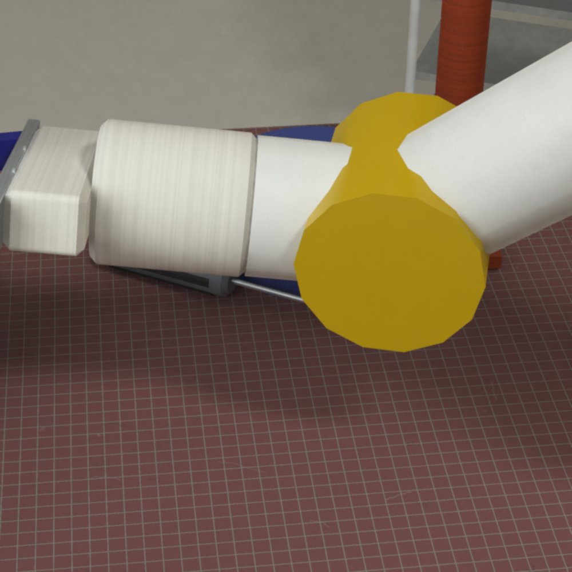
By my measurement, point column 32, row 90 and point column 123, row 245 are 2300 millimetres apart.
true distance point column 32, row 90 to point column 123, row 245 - 2300 millimetres.
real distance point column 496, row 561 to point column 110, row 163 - 252 millimetres.
